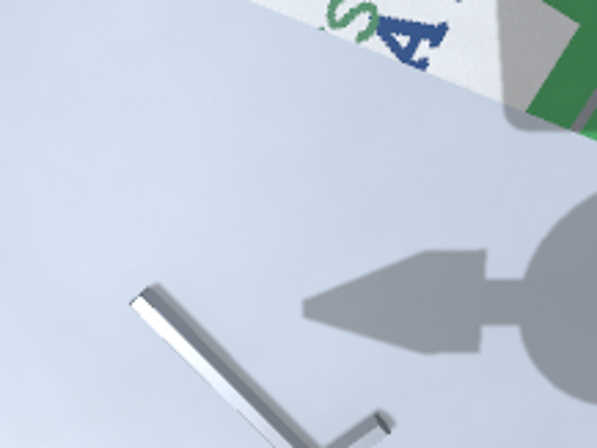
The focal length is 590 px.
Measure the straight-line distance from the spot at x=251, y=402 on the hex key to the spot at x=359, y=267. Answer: About 5.3 cm
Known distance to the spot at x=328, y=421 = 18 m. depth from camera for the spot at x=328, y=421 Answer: 18 m can't be right. It looks like about 18.1 cm.
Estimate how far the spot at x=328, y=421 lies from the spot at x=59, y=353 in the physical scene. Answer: About 8.8 cm
